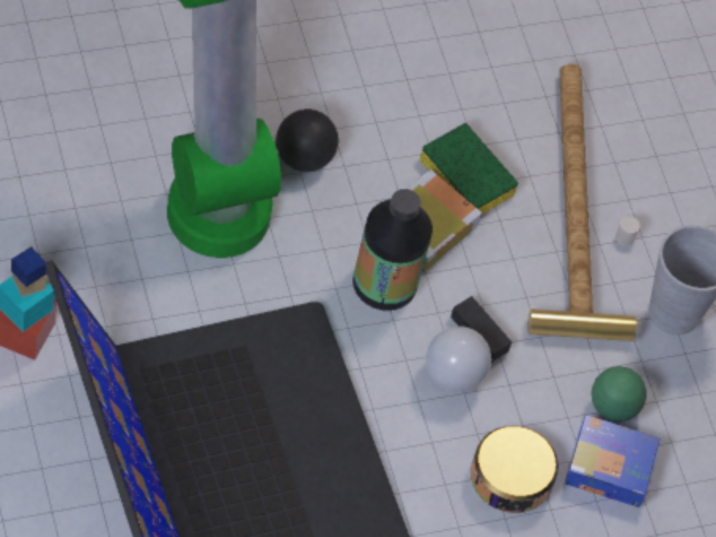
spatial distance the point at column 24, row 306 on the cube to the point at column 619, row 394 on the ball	0.6 meters
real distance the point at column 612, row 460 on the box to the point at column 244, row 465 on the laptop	0.37 meters
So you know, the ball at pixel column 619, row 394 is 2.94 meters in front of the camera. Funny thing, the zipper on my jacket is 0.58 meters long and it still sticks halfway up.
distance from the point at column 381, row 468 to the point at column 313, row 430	0.08 meters
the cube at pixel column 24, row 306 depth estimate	2.87 meters
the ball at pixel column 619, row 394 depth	2.94 meters
